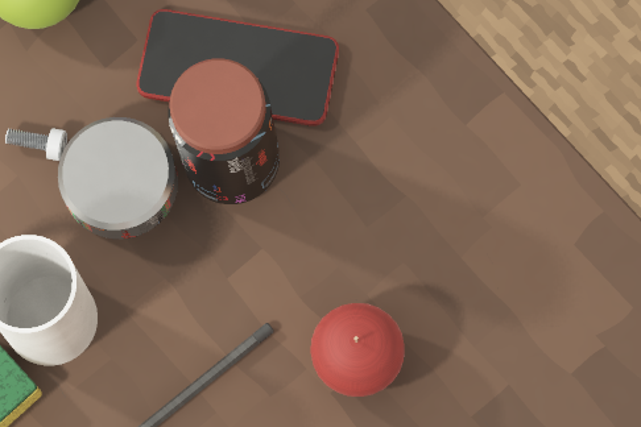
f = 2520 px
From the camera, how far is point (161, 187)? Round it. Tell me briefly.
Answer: Depth: 1.8 m.
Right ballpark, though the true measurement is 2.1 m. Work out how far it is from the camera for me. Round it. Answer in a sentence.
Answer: The depth is 2.1 m.
